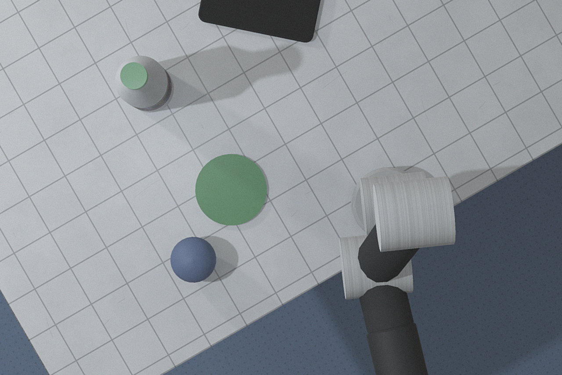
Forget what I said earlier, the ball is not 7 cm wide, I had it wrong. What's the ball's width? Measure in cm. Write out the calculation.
Distance from the camera ≈ 203.1 cm
Edge pixels: (170, 259), (216, 259)
Apparent size = 216 - 170 = 46 px
Focal length ≈ 1660 px
Actual size = distance from the camera * apparent size / focal length = 203.1 * 46 / 1660 = 5.6 cm
